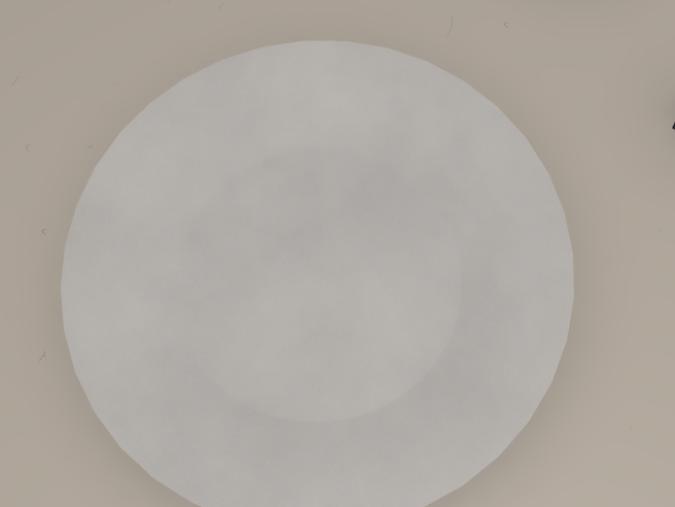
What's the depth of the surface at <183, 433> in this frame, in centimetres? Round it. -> Close to 53 cm.
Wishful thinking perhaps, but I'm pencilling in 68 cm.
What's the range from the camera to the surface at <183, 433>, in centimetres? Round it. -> About 53 cm.
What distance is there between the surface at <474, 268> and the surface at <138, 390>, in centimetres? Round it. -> About 16 cm.
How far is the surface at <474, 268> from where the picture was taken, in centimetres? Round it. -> Maybe 55 cm.
